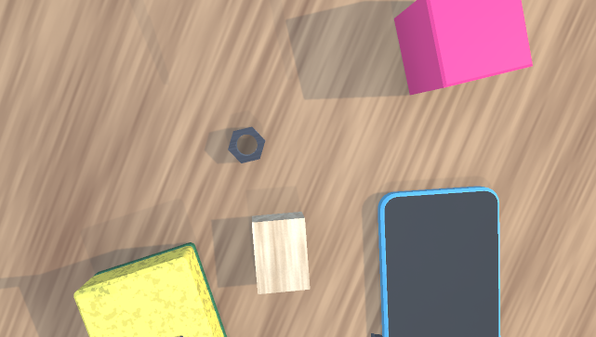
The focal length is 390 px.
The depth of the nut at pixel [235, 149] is 23 cm.
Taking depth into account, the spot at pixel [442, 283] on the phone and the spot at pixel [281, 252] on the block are 10 cm apart.
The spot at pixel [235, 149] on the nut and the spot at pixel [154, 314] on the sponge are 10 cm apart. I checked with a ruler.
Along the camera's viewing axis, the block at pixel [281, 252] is 23 cm out.
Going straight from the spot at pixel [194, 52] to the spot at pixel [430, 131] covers 15 cm.
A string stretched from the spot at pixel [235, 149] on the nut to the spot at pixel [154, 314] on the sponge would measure 10 cm.
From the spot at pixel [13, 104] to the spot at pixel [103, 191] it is 7 cm.
